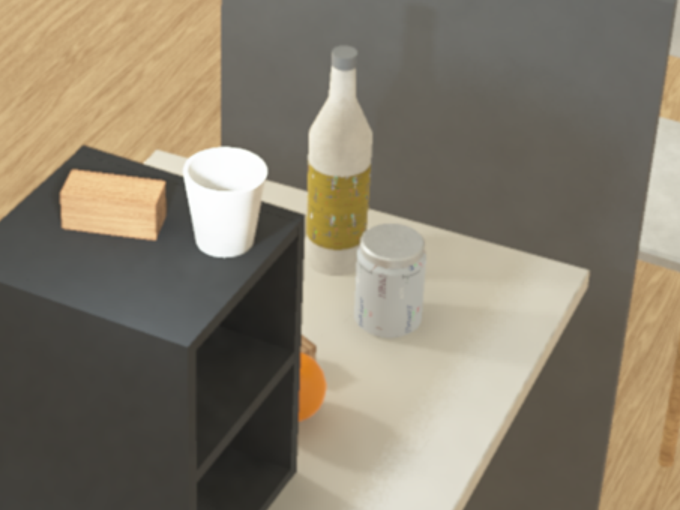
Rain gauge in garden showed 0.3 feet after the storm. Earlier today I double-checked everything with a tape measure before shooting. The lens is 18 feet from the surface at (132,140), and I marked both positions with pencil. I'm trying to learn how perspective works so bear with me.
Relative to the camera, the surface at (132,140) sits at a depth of 18 feet.
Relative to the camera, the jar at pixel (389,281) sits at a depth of 9.5 feet.
